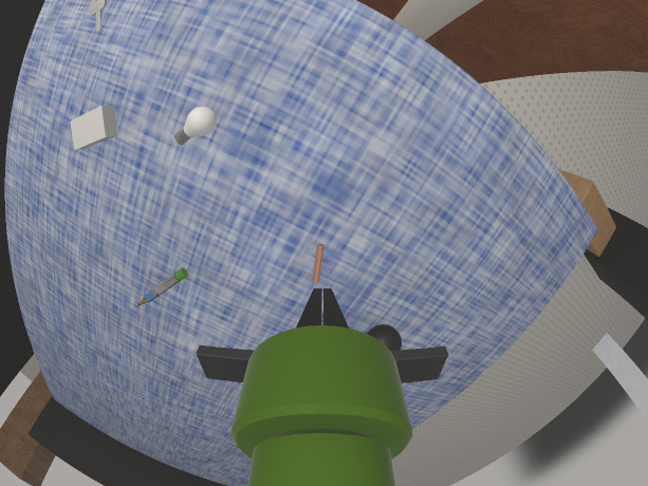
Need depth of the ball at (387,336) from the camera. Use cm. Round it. 27
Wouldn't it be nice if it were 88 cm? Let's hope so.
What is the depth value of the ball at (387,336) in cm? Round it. 27
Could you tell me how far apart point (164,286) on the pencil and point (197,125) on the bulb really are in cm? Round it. 18
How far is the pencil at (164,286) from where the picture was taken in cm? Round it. 27
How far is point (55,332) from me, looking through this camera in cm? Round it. 33
